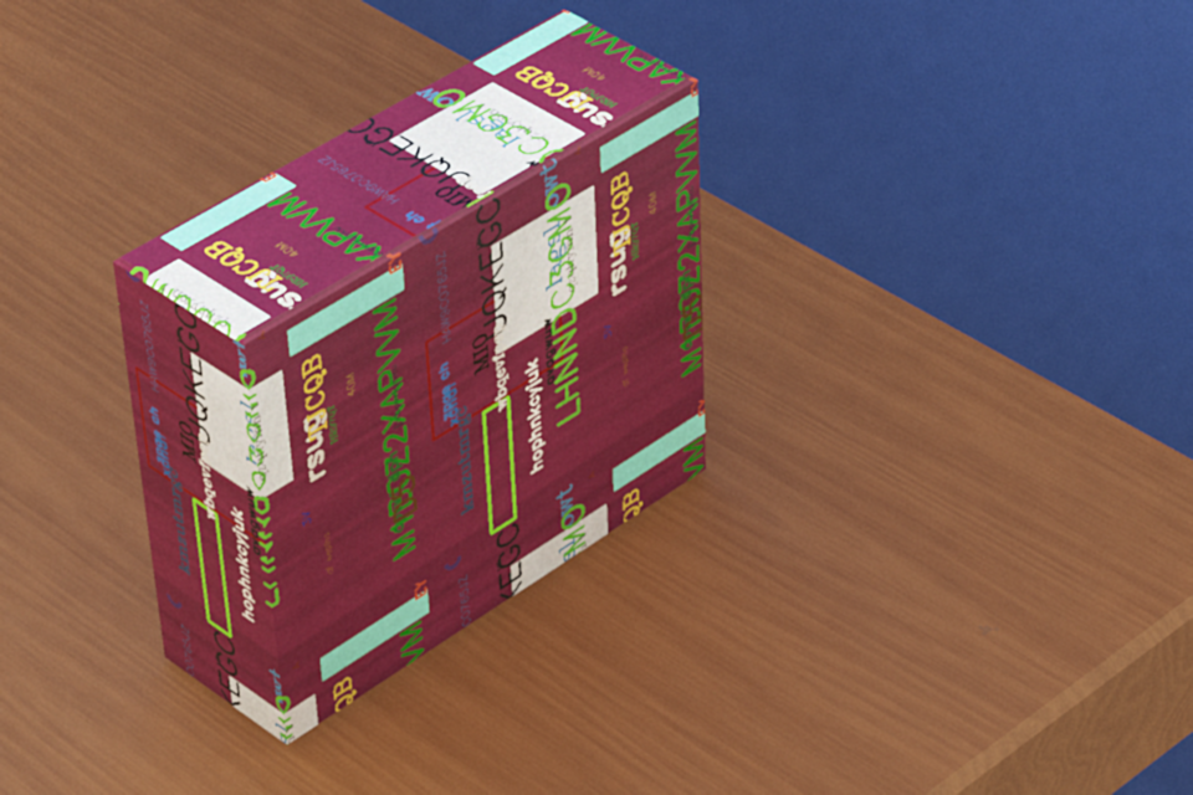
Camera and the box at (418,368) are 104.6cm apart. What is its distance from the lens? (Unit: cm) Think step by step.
Depth ≈ 104.6 cm (as stated)
Answer: 104.6 cm
